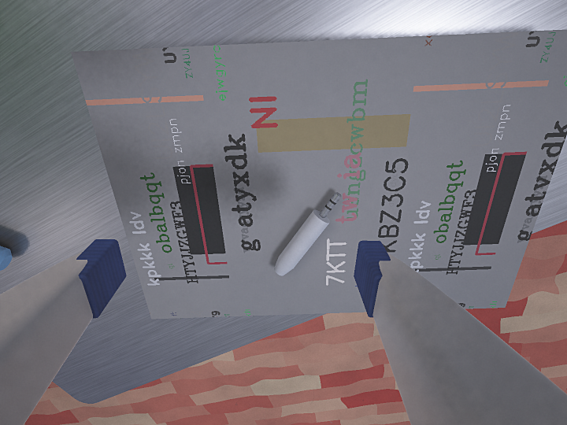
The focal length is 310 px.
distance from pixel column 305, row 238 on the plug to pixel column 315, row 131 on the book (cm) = 5
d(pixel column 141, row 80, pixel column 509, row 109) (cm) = 15.6
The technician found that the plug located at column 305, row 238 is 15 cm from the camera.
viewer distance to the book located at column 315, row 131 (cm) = 13.7
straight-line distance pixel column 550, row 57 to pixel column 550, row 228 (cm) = 11.4
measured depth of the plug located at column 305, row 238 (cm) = 15
